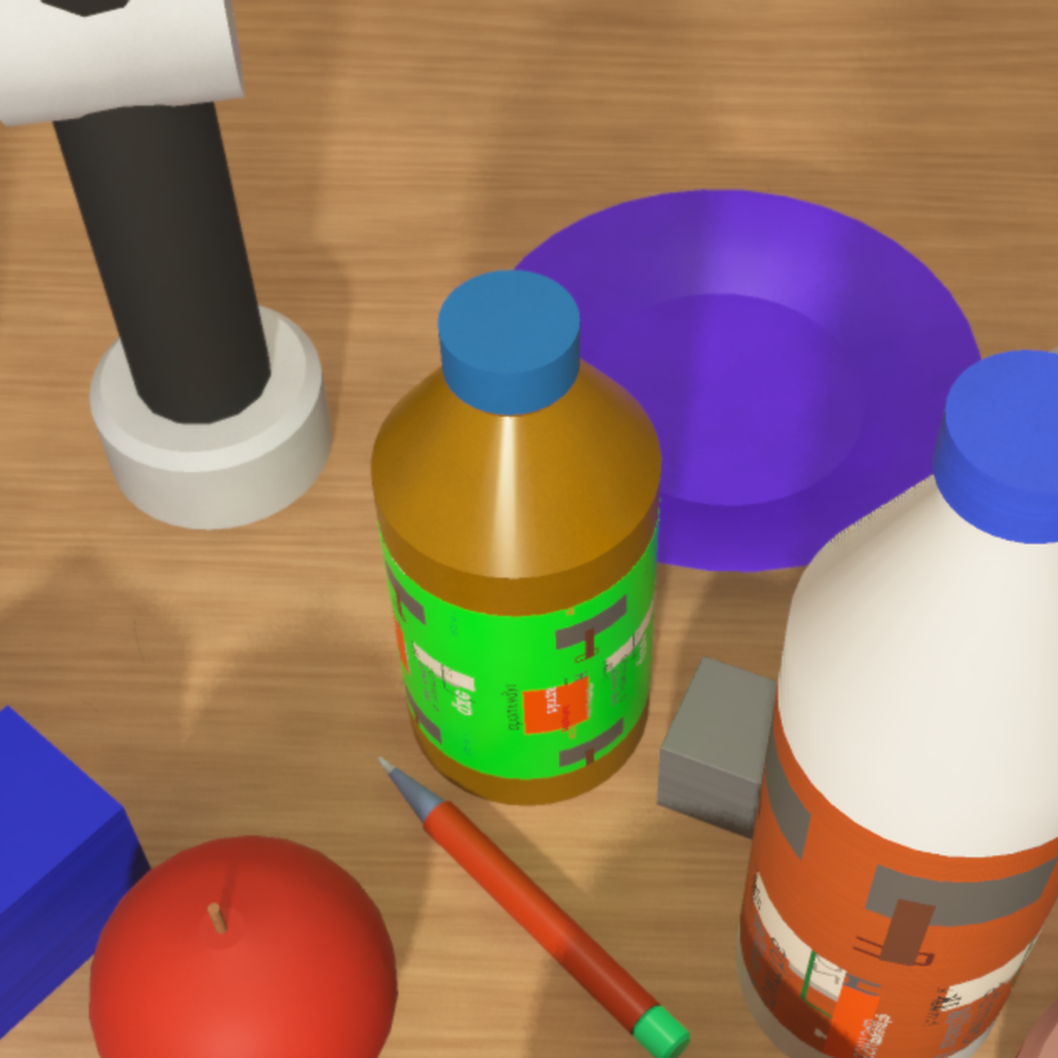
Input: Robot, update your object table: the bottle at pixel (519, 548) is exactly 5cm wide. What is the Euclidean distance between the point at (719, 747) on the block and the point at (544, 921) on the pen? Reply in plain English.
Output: Straight line: 4.9cm.
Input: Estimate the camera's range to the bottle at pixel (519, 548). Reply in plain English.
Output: 30.6cm from the camera.
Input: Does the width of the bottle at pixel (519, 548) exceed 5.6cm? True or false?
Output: false
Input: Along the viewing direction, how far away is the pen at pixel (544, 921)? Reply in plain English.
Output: 35.2cm.
